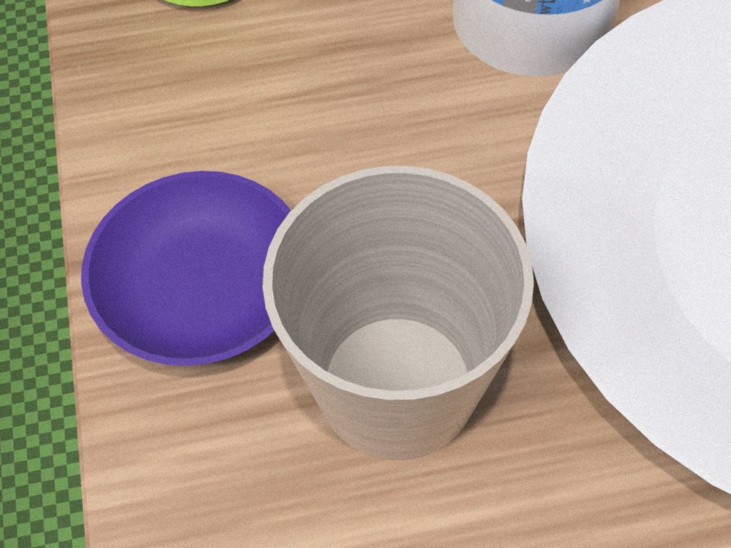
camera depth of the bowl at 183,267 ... 44.7 centimeters
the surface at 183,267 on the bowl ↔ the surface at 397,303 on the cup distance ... 9.1 centimeters
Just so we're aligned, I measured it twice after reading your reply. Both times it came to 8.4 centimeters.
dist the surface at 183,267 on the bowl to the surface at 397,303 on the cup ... 8.4 centimeters
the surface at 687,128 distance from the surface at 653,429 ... 14.1 centimeters
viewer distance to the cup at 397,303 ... 39.4 centimeters
